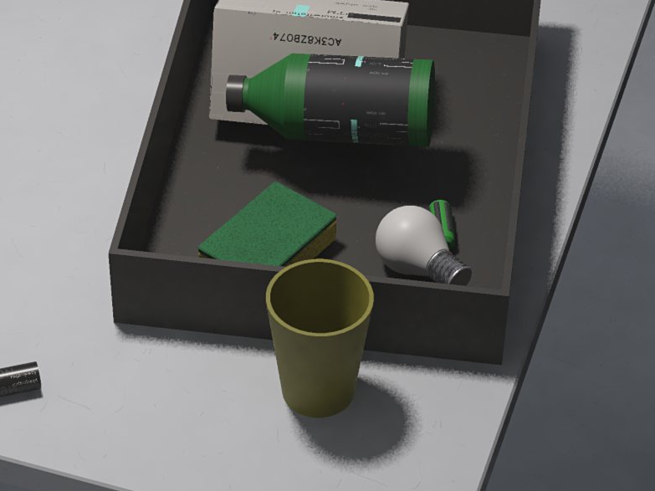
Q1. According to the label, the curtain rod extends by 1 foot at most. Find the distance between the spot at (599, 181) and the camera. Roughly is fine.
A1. I'd estimate 10 feet.

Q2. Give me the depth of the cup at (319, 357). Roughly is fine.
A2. The cup at (319, 357) sits about 5 feet away.

